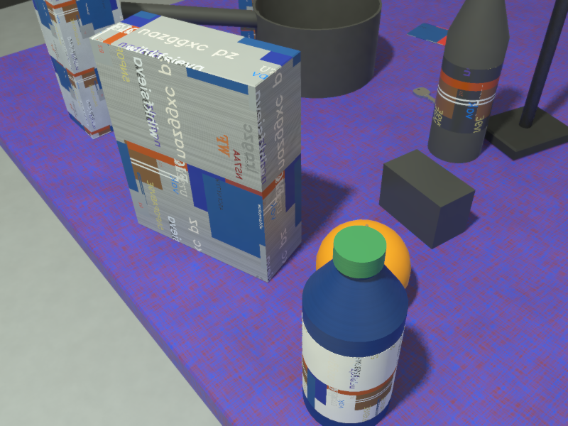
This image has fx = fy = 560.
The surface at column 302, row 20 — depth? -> 33.1 inches
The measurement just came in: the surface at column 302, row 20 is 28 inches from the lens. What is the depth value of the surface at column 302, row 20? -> 28 inches
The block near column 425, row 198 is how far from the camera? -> 17.1 inches
